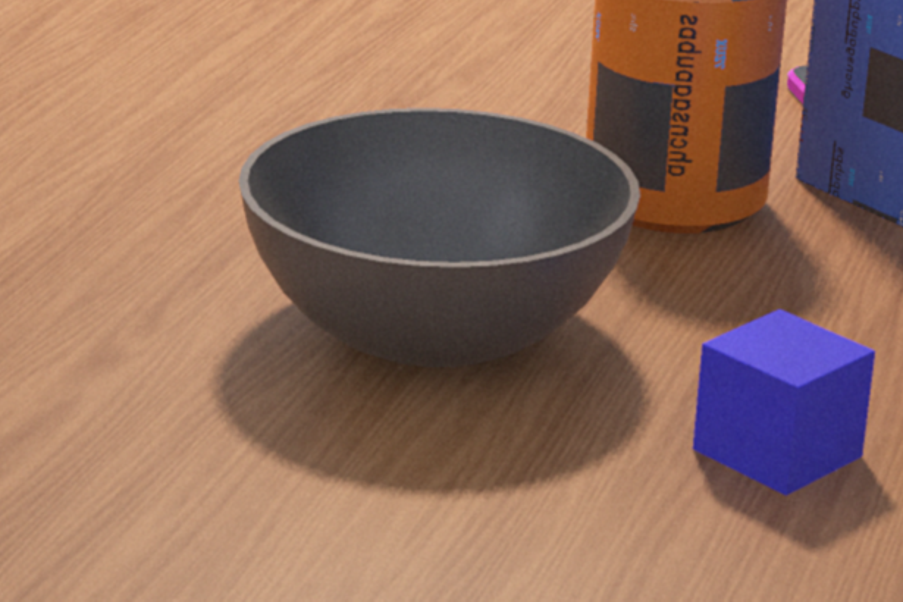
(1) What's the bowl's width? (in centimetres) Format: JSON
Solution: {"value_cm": 12.4}
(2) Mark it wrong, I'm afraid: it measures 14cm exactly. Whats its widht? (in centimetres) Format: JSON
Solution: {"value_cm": 14}
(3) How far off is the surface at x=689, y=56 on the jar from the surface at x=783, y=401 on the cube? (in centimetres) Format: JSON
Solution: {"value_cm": 21.6}
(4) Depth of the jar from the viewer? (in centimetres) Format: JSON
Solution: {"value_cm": 102.6}
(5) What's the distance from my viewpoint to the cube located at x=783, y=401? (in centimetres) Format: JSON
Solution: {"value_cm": 85.5}
